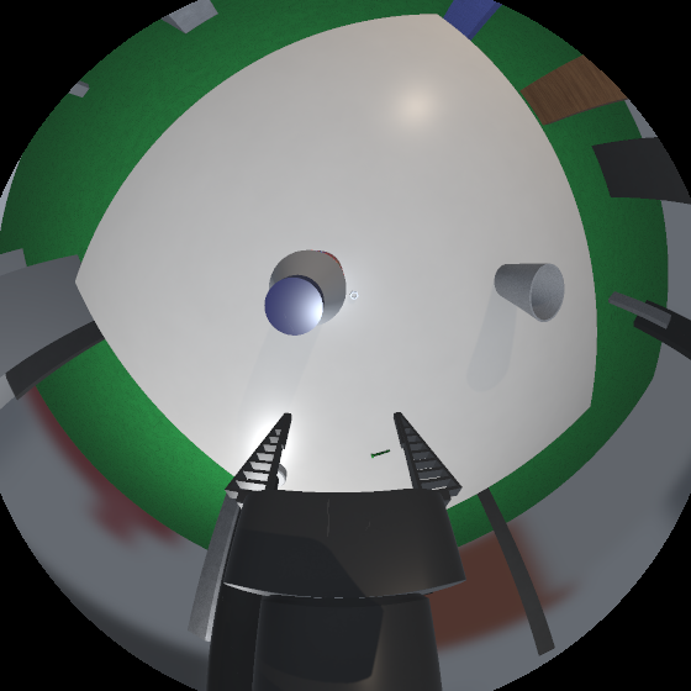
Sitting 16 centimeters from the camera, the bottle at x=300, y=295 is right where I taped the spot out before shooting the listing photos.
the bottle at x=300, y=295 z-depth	16 centimeters
